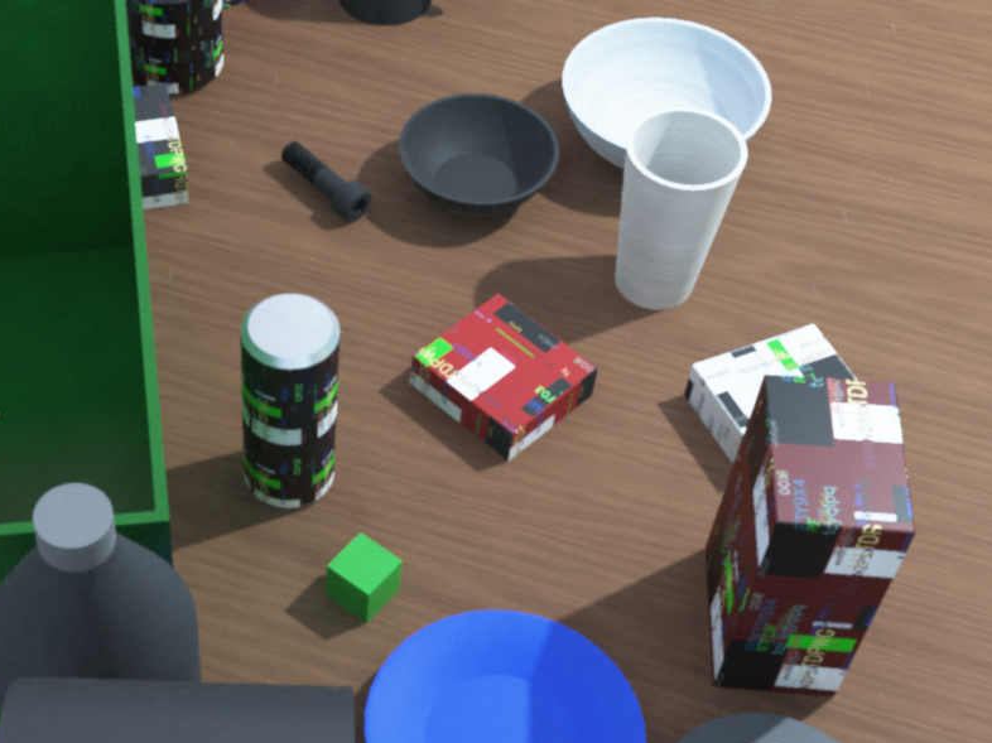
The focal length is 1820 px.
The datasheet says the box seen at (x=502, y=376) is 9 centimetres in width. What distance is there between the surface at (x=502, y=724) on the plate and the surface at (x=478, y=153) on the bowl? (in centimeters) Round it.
45

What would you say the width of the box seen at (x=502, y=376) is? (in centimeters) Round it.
9

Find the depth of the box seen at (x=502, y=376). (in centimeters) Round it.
112

